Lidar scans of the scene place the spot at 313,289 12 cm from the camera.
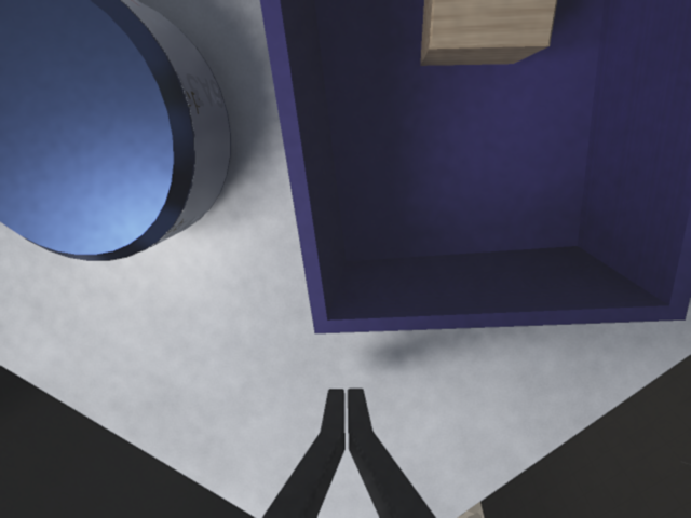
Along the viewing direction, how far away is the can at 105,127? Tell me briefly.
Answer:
It's 12.7 cm away.
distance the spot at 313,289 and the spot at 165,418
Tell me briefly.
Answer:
It comes to 18.1 cm.
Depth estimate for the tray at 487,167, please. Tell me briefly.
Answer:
The depth is 15.4 cm.
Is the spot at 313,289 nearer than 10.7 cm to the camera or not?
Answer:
nope
